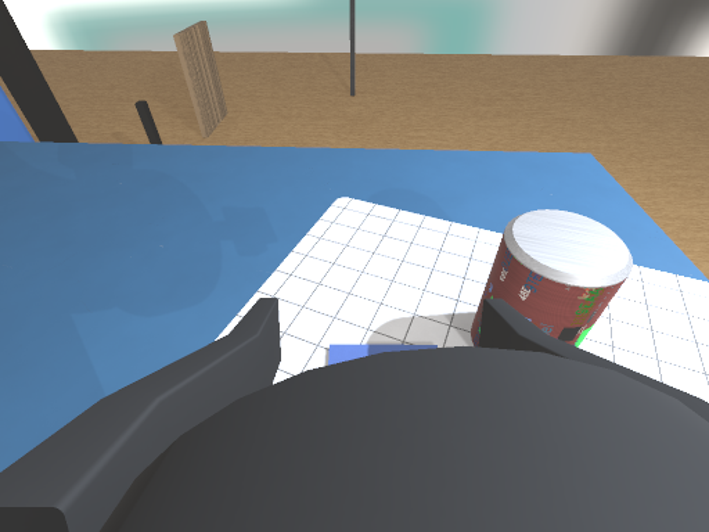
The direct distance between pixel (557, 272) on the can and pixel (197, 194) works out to 42.5 cm.
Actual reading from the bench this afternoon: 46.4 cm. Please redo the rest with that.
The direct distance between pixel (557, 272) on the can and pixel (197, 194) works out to 46.4 cm.
